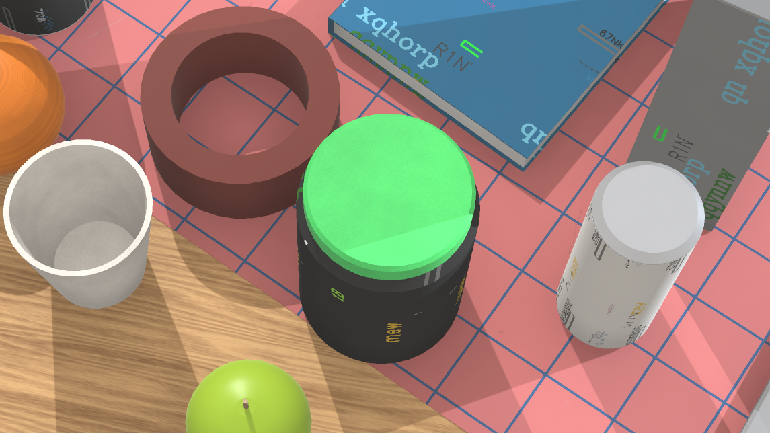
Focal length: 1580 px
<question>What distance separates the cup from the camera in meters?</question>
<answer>0.884</answer>
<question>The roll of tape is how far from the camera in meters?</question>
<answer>0.907</answer>
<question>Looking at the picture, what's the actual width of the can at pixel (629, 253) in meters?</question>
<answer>0.052</answer>
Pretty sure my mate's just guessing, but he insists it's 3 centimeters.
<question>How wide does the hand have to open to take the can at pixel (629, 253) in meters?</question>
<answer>0.052</answer>
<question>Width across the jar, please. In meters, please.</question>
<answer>0.085</answer>
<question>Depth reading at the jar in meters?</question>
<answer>0.739</answer>
